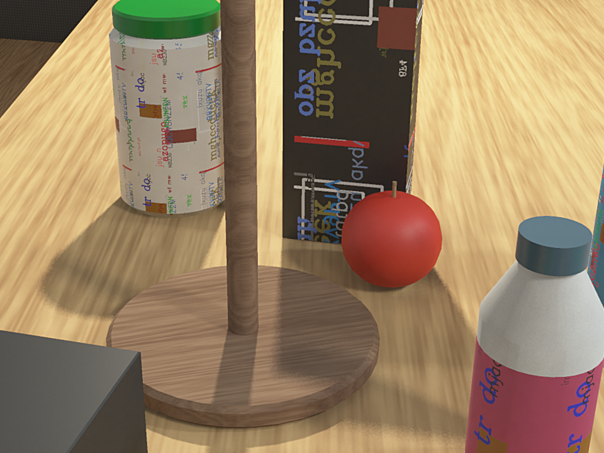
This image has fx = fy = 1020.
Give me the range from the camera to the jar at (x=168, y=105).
around 69.3 cm
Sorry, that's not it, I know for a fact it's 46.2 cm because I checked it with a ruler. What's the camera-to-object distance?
46.2 cm
